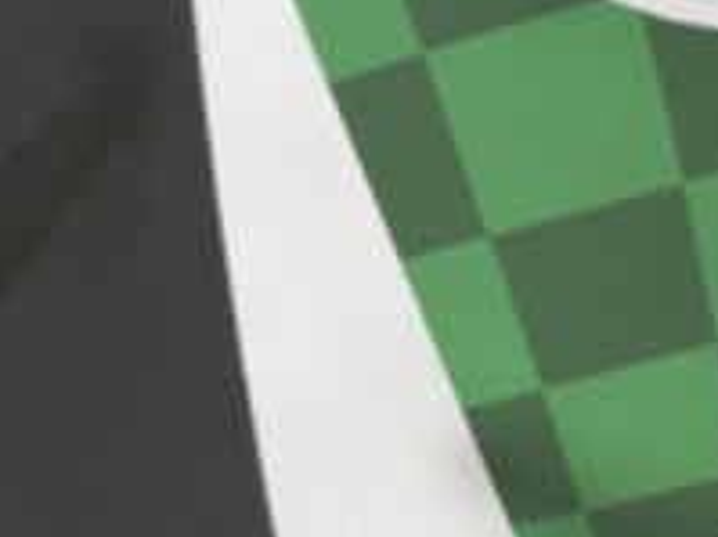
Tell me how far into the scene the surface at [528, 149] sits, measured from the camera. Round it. 16 cm.
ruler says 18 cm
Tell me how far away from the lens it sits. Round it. 18 cm.
